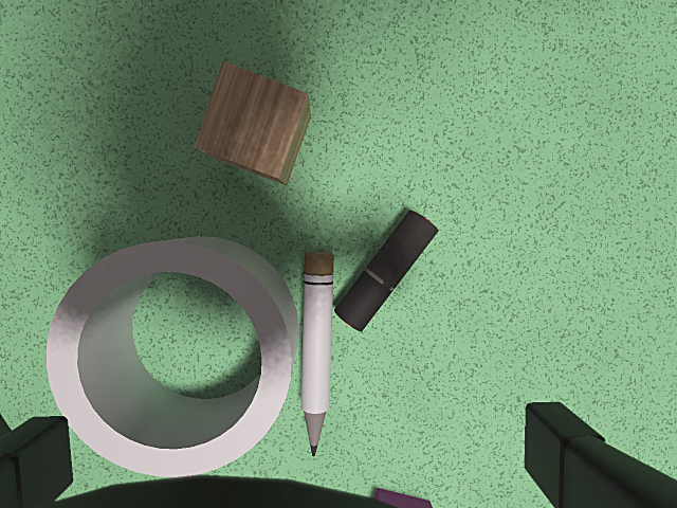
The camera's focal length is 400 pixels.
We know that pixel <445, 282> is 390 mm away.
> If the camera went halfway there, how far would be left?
195 mm
